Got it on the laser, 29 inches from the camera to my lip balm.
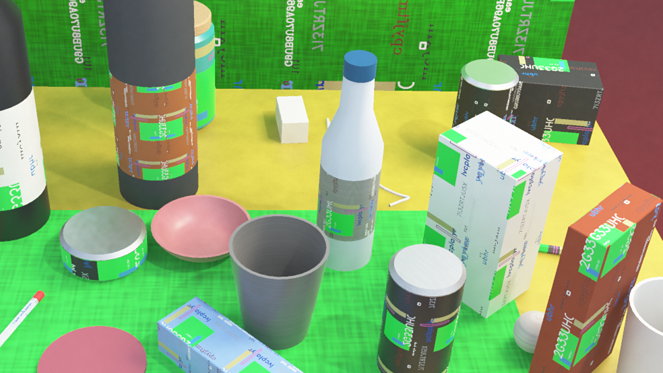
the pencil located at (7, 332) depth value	34 inches
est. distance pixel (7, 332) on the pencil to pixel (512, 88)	23 inches
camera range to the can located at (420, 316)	31 inches
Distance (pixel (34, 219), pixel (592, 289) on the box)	22 inches
